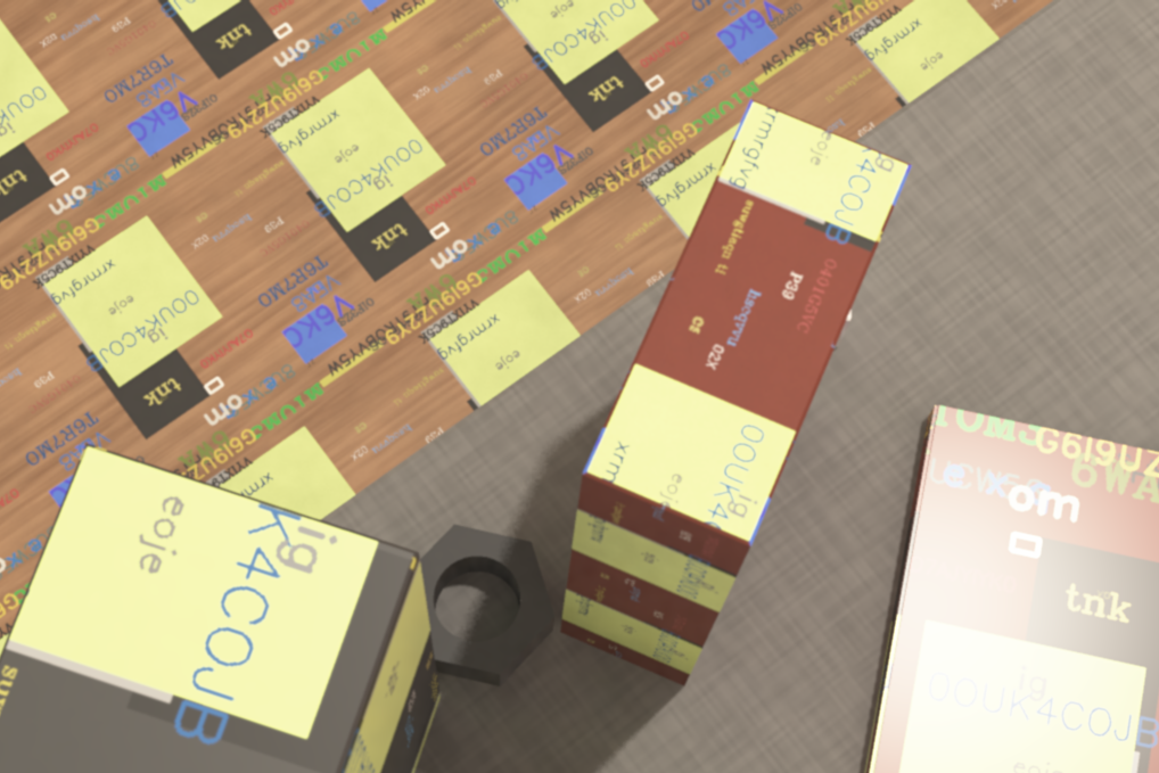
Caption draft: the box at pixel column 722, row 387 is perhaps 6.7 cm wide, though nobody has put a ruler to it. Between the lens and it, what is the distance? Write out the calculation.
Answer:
Real size ≈ 3.8 cm
Endpoints: (636, 355), (801, 427)
Size in pixels = √((801 - 636)² + (427 - 355)²) = 180 px
Focal length ≈ 2250 px
Depth = focal length × real size / size in pixels = 2250 × 3.8 / 180 = 47.5 cm
